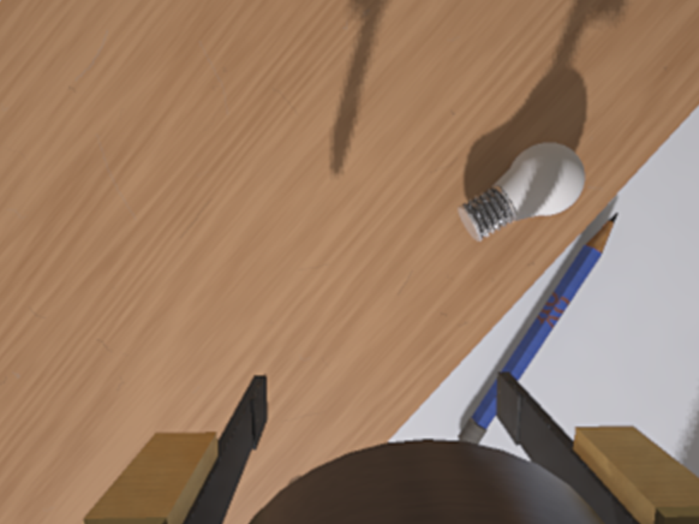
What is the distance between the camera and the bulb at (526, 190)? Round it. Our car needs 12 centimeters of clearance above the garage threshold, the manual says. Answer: That's 16 centimeters.
